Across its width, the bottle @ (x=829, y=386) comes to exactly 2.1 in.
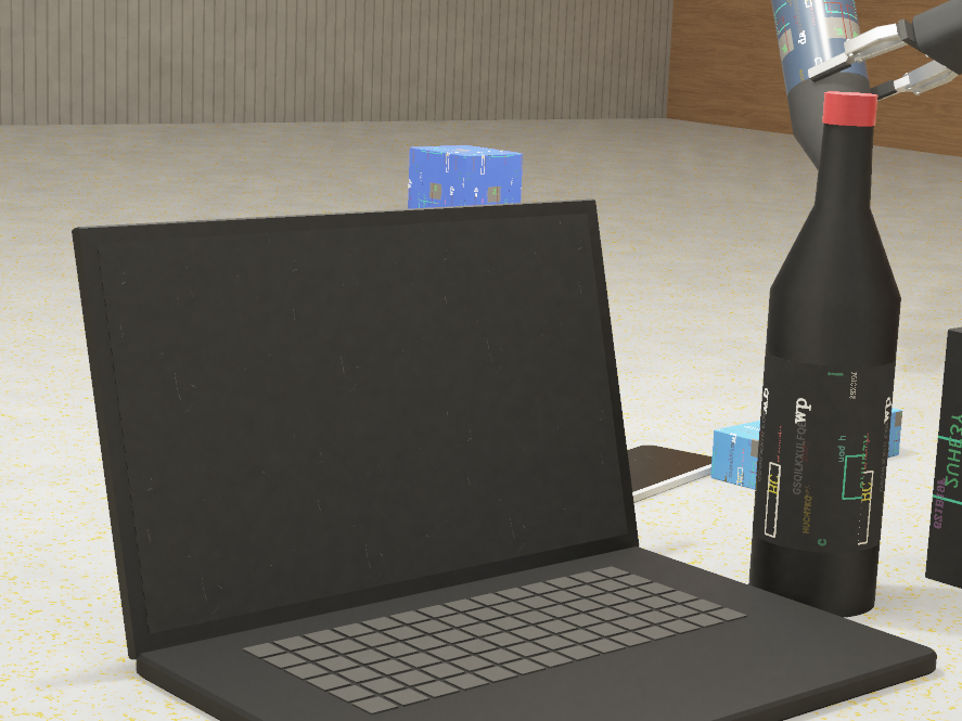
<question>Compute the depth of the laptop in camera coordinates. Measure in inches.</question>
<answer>approx. 32.4 in</answer>
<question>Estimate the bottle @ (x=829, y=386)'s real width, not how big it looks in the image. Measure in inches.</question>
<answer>2.1 in</answer>
